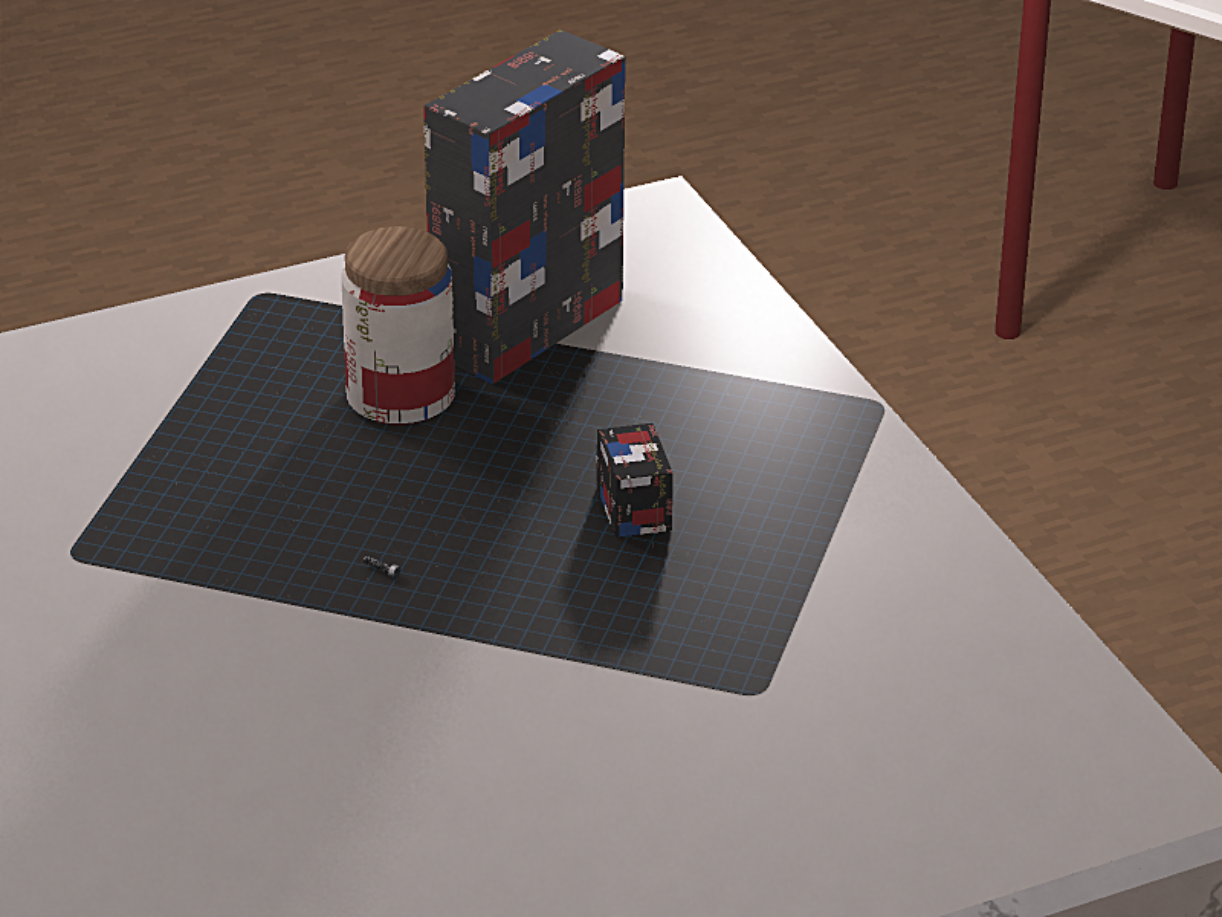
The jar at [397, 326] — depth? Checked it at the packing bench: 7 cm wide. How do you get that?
True size ≈ 7.0 cm, as given
Endpoints: (344, 327), (452, 323)
Apparent size = sqrt((452 - 344)^2 + (327 - 323)^2) = 108 px
Focal length ≈ 3450 px
Distance from the camera = focal length * true size / apparent size = 3450 * 7.0 / 108 = 223.6 cm
